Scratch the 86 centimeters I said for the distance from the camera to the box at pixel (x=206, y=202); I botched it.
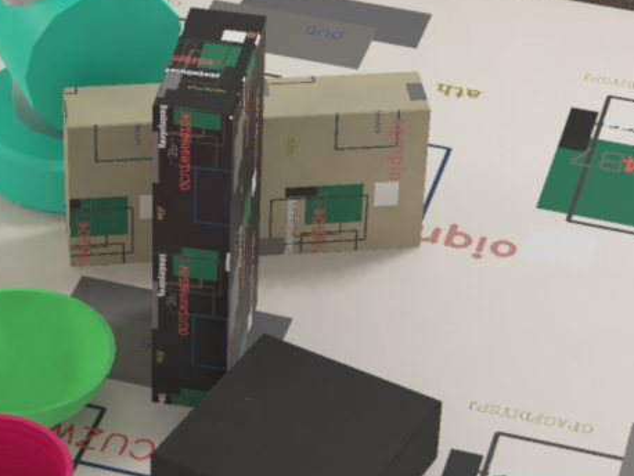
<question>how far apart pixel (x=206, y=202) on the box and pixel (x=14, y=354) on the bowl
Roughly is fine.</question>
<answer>~16 centimeters.</answer>
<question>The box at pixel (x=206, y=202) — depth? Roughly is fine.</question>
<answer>~118 centimeters.</answer>
